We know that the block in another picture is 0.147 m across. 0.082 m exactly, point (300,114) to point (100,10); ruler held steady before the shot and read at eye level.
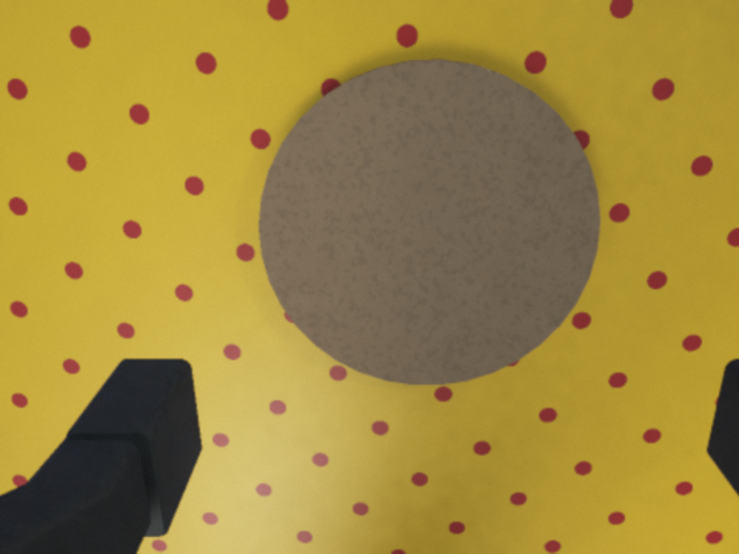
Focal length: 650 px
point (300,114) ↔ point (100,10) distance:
0.082 m
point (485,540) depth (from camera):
0.322 m
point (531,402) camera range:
0.292 m
